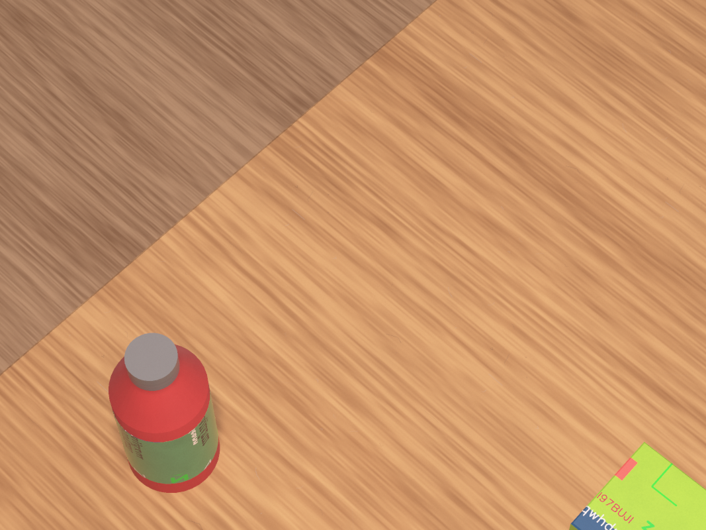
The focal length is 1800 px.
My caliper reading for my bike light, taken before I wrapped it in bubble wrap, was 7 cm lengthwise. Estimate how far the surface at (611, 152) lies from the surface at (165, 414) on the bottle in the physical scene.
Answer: 38.3 cm
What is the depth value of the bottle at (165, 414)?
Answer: 102.1 cm
